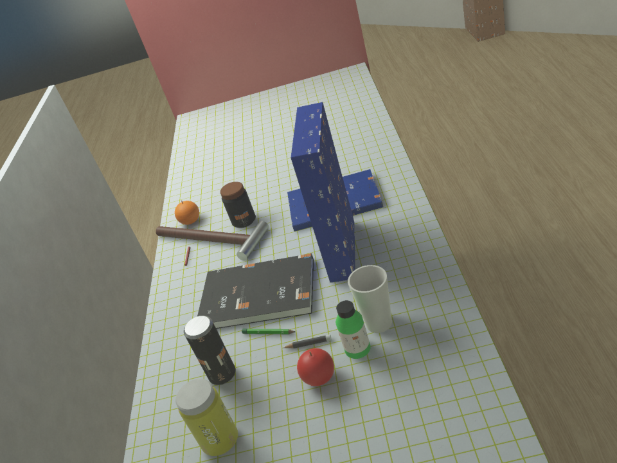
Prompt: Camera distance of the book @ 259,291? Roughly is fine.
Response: About 51 inches.

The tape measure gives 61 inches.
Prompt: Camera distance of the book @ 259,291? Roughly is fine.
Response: That's 61 inches.

